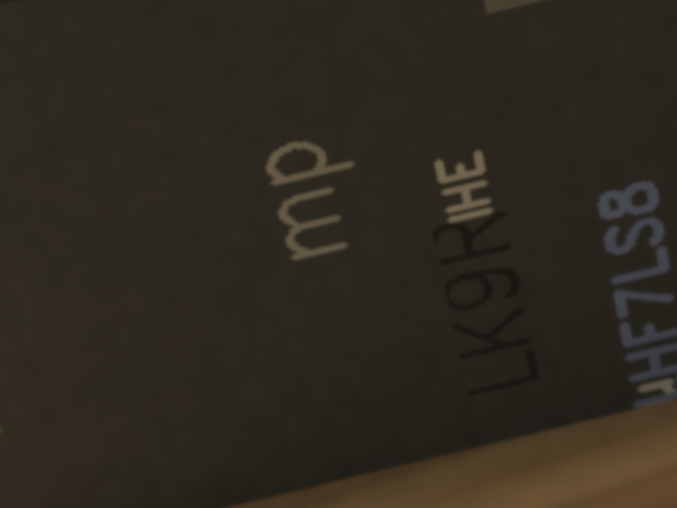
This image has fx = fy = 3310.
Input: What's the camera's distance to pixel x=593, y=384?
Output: 355 mm
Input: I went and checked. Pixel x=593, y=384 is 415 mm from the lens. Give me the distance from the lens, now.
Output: 415 mm
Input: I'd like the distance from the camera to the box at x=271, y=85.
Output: 372 mm
